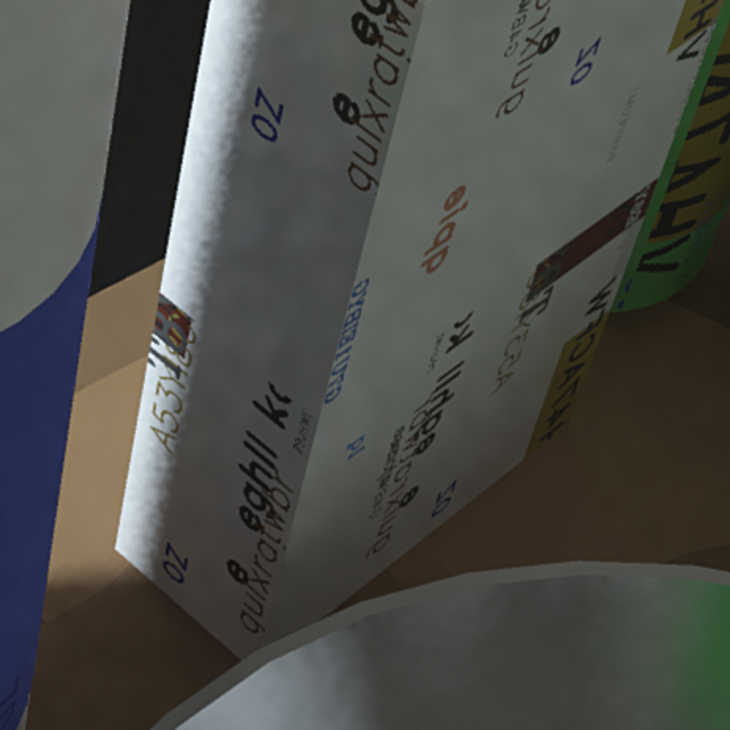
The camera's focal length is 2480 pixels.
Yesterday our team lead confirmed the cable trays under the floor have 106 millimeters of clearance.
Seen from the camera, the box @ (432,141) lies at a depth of 376 millimeters.
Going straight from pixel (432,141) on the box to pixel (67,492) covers 141 millimeters.
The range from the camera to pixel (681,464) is 519 millimeters.
